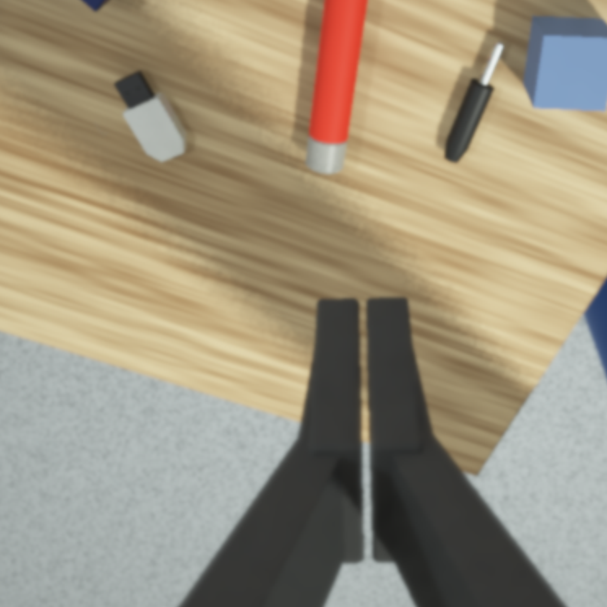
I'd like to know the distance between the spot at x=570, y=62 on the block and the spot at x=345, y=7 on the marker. I get 8.7 cm.
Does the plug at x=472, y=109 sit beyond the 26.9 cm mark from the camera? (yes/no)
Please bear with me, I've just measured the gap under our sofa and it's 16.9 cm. Yes
